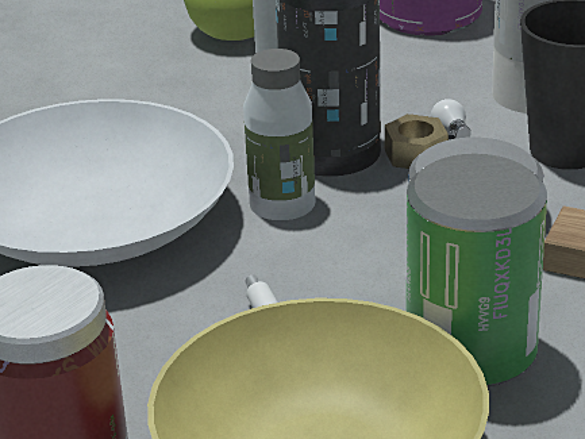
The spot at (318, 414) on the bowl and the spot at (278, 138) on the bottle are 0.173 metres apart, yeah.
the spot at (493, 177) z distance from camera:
0.68 metres
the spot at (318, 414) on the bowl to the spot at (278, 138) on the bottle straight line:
0.173 metres
